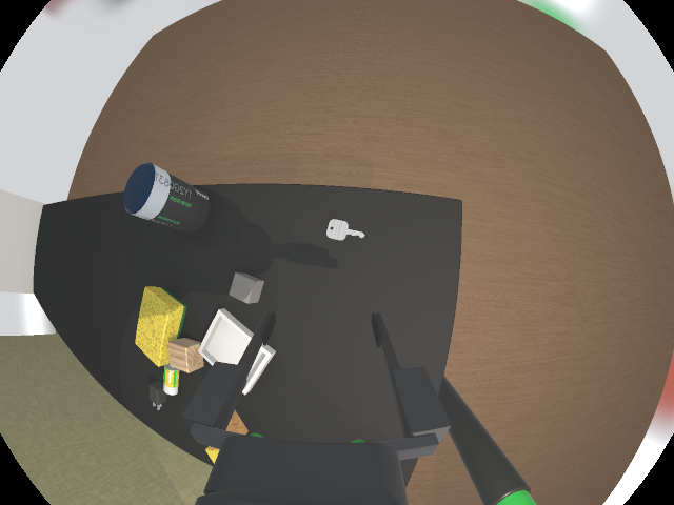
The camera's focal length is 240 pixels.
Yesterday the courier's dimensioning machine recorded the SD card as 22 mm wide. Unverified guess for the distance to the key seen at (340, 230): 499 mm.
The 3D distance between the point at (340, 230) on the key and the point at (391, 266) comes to 73 mm.
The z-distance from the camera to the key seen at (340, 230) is 281 mm.
